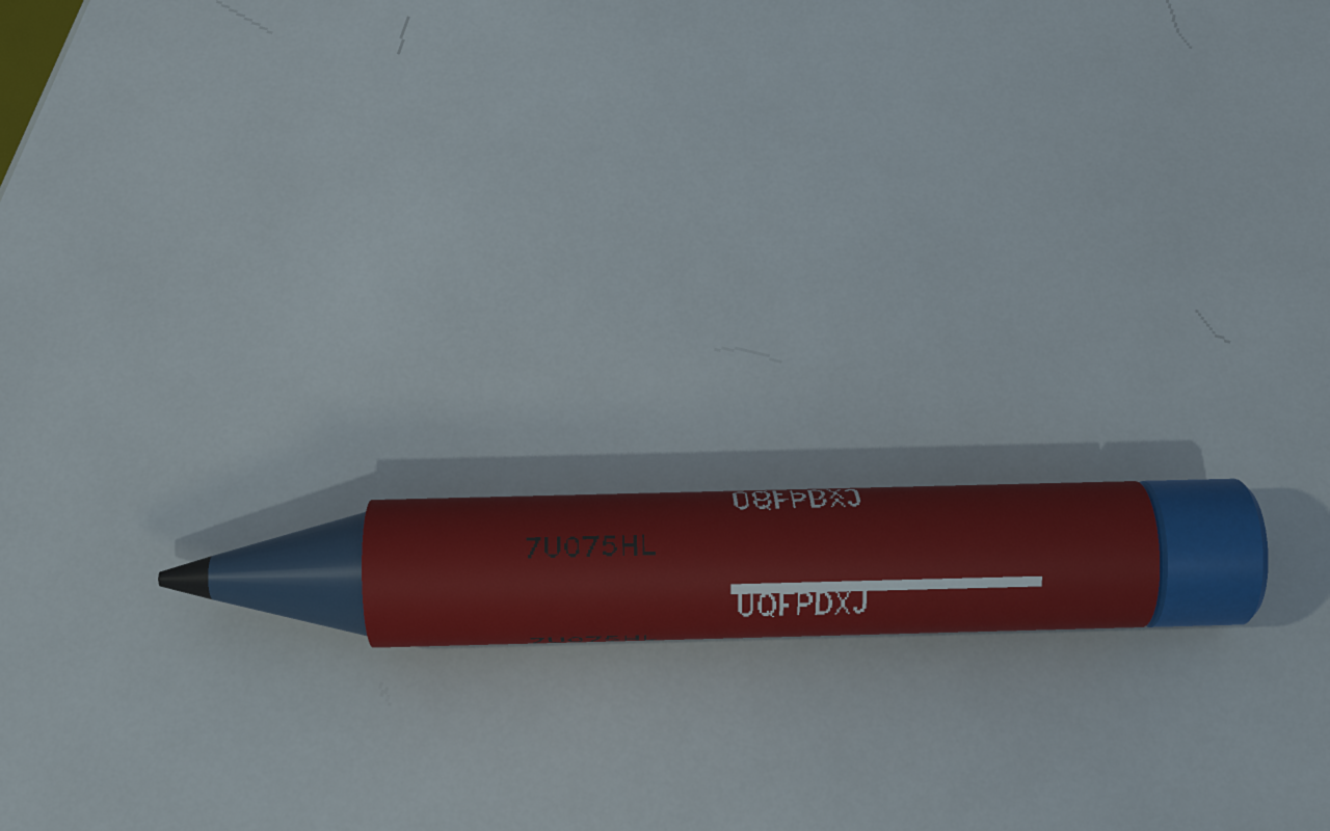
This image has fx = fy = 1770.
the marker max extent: 13.6 cm
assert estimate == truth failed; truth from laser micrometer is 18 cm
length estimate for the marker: 18 cm
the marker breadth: 2.4 cm
